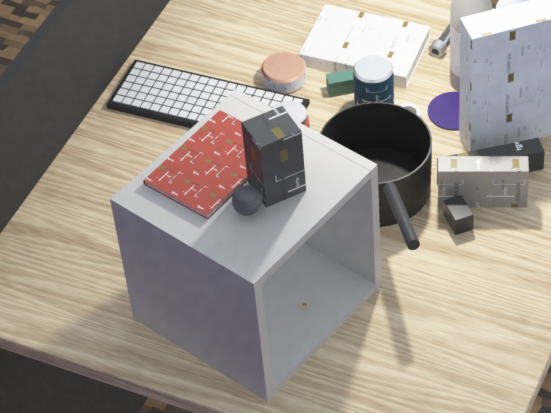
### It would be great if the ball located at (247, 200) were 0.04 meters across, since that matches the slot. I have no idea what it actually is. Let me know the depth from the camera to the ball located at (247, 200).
2.81 meters.

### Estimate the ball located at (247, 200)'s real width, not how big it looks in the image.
0.05 meters.

